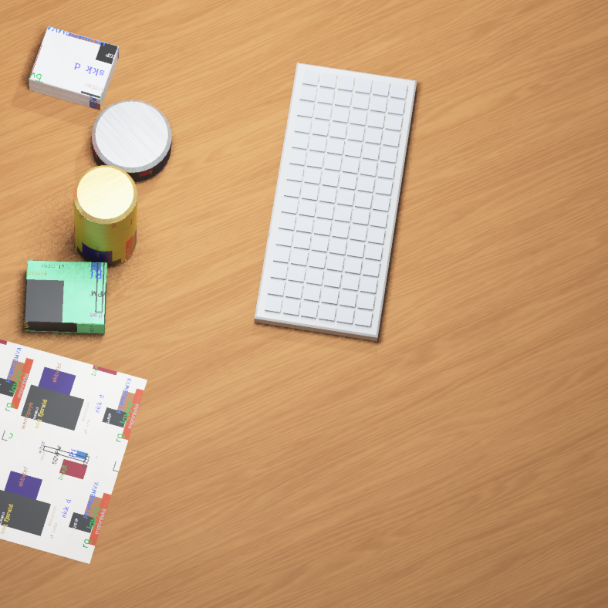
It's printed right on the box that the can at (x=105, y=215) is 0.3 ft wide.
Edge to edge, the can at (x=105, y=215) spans 0.3 ft.
